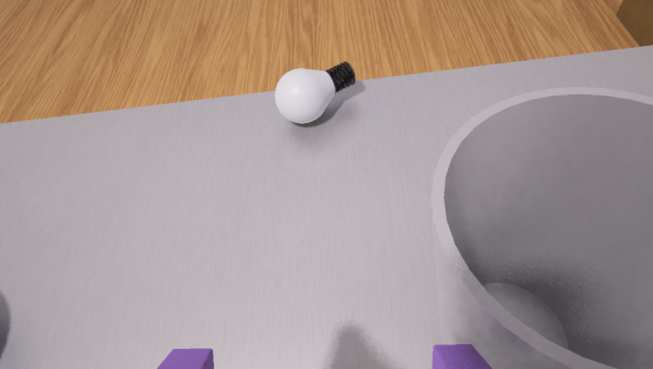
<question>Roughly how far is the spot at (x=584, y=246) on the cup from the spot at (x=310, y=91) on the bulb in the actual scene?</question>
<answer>The direct distance between the spot at (x=584, y=246) on the cup and the spot at (x=310, y=91) on the bulb works out to 17 centimetres.</answer>
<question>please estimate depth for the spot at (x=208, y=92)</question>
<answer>Measured from the camera, the spot at (x=208, y=92) is 136.5 centimetres away.</answer>
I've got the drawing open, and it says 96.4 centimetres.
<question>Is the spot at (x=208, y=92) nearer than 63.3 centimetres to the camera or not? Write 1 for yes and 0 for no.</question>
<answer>0</answer>
